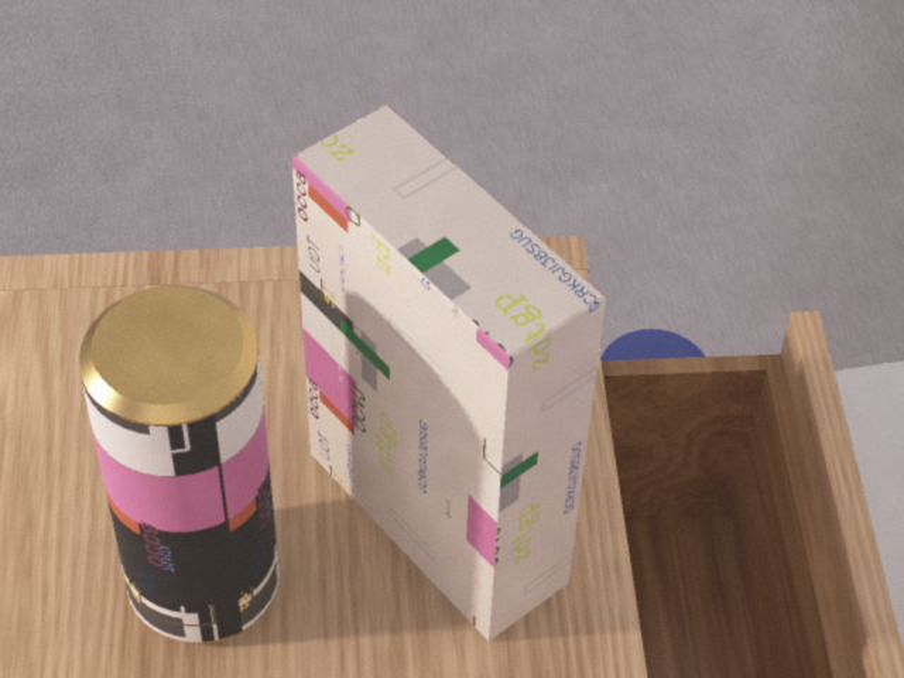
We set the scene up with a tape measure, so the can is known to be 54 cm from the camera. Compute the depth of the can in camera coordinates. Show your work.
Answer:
Depth ≈ 54.0 cm (given)
No estimate is needed, so the answer is 54.0 cm.
